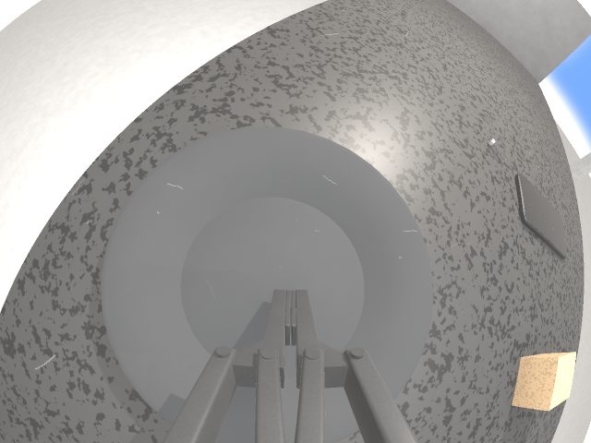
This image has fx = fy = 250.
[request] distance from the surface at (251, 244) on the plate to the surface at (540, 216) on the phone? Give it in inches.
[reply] about 13.2 in
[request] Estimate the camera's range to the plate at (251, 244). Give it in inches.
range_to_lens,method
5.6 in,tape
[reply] 5.6 in
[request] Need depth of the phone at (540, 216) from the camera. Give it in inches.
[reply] about 8.8 in
